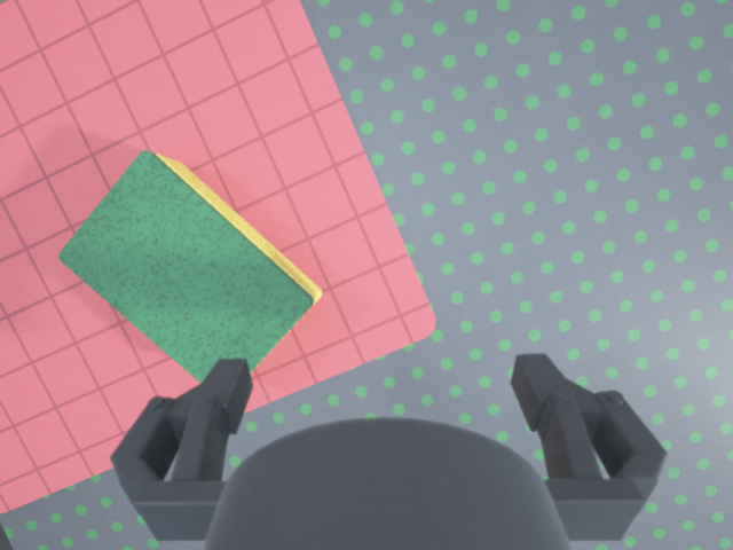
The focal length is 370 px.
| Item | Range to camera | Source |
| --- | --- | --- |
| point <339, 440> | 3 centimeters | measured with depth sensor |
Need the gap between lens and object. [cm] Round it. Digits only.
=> 3
